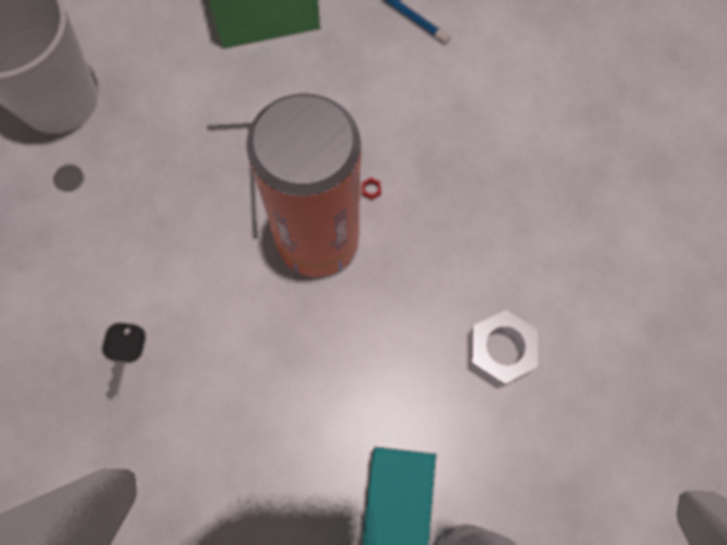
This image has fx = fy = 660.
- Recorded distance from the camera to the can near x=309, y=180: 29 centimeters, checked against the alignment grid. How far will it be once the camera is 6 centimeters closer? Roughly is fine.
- 23 centimeters
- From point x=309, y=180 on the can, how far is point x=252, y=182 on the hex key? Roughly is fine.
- around 15 centimeters
